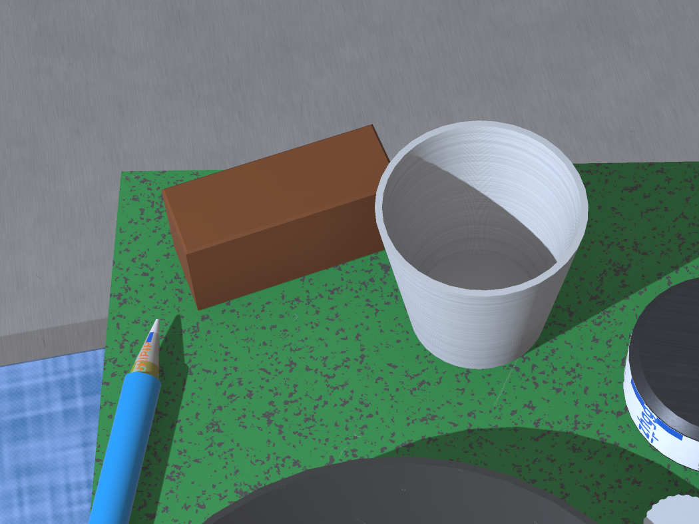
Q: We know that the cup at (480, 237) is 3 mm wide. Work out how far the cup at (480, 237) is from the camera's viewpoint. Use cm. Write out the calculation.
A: 3 mm can't be right, so I'll go by the picture.
Real span ≈ 8.6 cm
Opposite edges: (393, 273), (587, 205)
Span in the image = √((587 - 393)² + (273 - 205)²) = 206 px
Focal length ≈ 1770 px
Depth = focal length × real span / span in the image = 1770 × 8.6 / 206 = 73.9 cm
